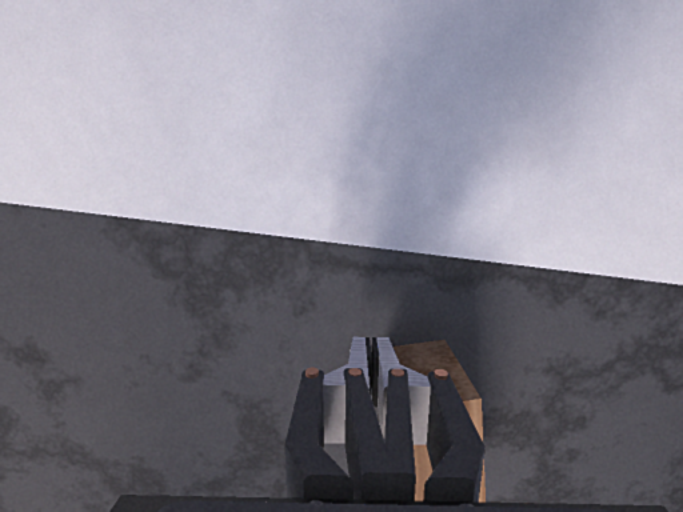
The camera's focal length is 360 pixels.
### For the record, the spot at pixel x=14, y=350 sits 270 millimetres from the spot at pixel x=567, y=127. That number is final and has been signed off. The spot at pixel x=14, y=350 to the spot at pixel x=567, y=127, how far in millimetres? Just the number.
270

